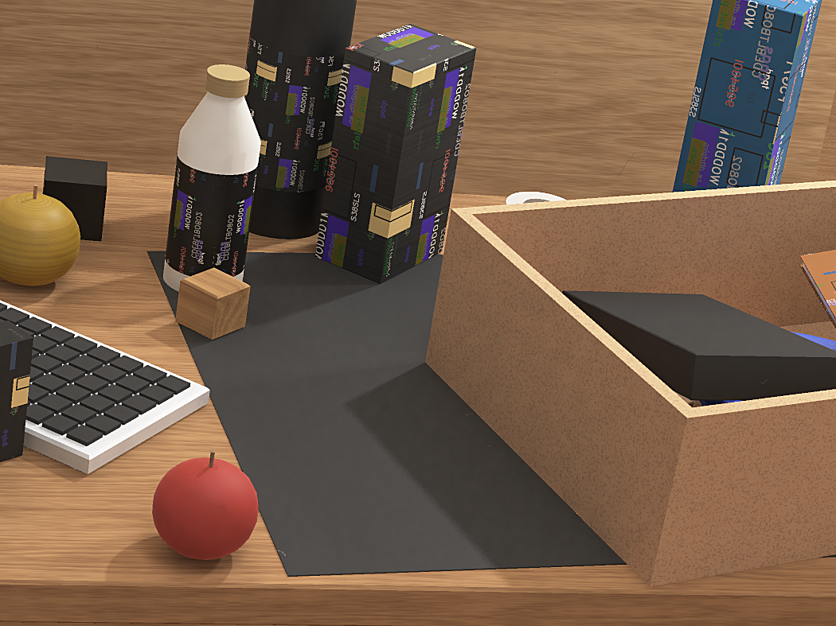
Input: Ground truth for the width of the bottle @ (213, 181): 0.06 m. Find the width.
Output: 0.06 m
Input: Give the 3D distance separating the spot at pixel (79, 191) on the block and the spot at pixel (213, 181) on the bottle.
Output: around 0.14 m
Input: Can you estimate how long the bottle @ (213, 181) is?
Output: around 0.16 m
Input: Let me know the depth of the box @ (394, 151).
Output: around 1.93 m
